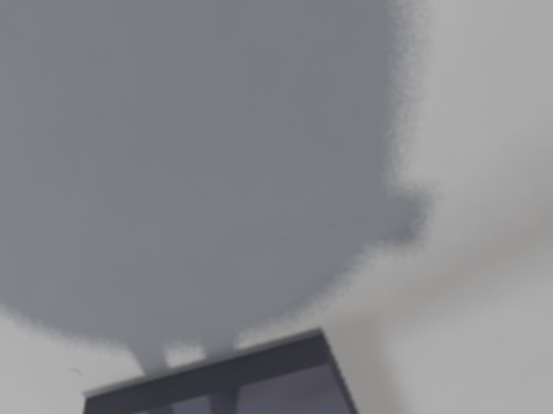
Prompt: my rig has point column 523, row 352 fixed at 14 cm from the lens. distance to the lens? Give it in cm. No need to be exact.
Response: 14

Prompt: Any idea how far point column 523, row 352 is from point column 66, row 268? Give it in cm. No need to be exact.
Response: 9

